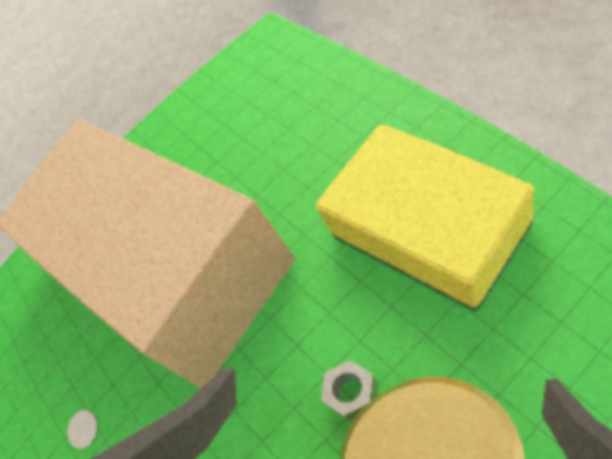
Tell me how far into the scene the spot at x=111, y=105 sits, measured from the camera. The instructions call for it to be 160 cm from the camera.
roughly 169 cm
